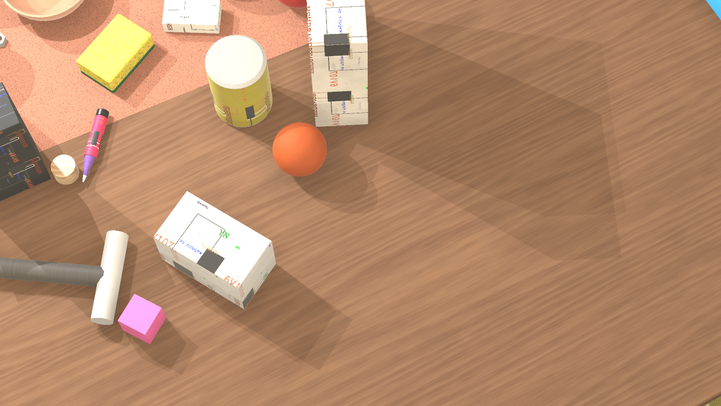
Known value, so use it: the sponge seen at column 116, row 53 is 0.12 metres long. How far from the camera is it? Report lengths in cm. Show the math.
Actual size = 12.0 cm (your figure)
Edge pixels: (92, 79), (139, 26)
Size in pixels = sqrt((139 - 92)**2 + (79 - 26)**2) = 71 px
Focal length ~ 1300 px
Depth = focal length * actual size / size in pixels = 1300 * 12.0 / 71 = 219.7 cm
